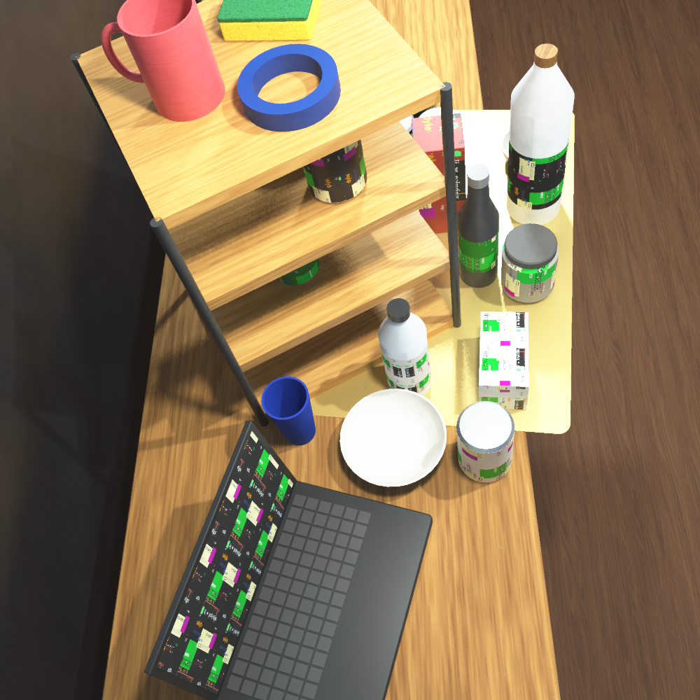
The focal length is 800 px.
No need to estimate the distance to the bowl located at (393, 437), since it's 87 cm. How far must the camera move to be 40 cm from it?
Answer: That comes to 47 cm.
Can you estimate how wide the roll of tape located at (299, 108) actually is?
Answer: 8 cm
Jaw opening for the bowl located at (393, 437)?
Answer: 11.3 cm
